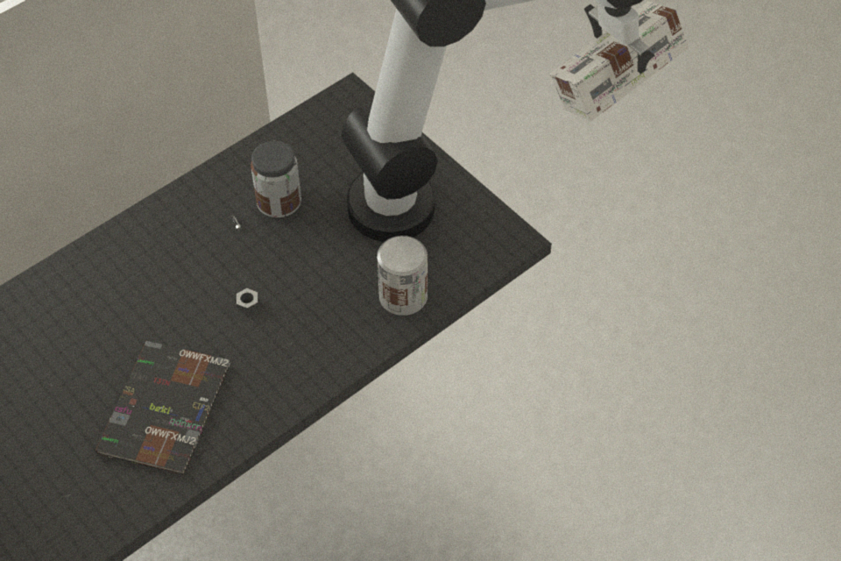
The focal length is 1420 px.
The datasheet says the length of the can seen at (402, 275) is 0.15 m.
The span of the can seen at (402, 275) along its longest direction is 0.15 m.
